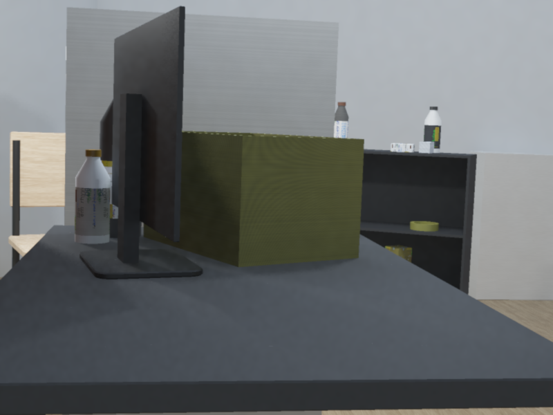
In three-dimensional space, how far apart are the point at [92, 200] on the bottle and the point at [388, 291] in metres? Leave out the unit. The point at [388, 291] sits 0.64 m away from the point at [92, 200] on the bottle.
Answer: 0.64
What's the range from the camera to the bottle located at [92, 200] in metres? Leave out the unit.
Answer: 1.56
